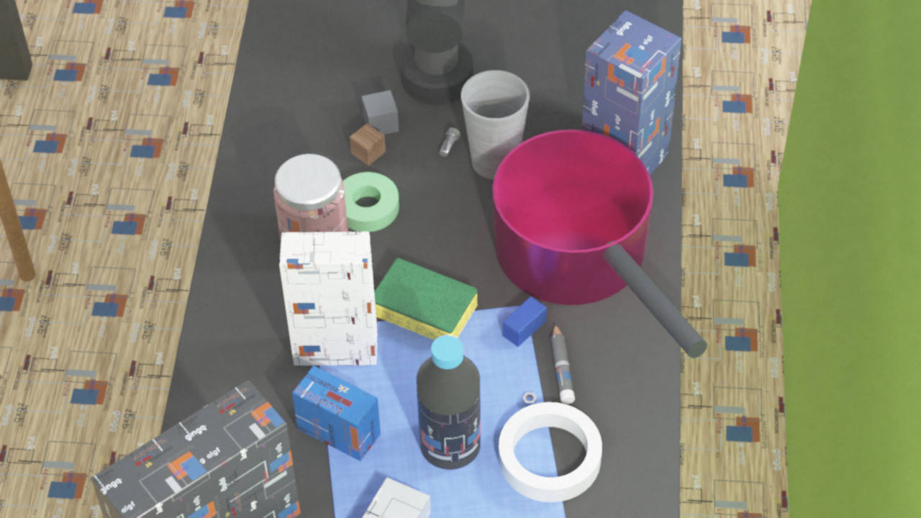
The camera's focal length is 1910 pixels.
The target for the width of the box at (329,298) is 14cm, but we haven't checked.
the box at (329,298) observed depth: 191cm
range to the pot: 212cm
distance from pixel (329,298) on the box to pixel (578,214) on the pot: 35cm
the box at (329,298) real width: 9cm
